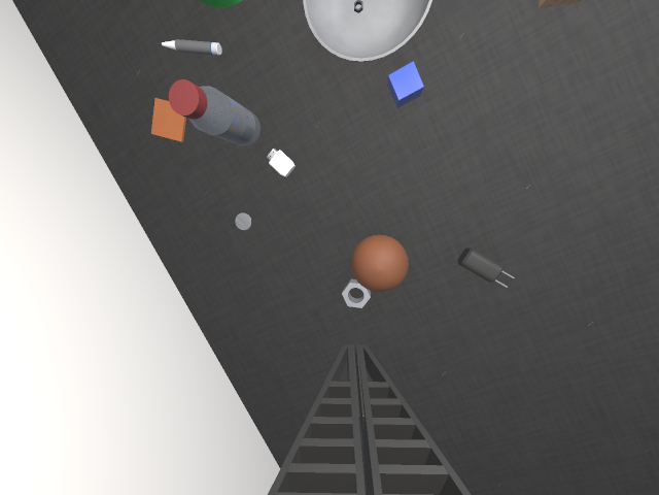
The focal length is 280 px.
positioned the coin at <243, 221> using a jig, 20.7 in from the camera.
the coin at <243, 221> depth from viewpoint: 20.7 in
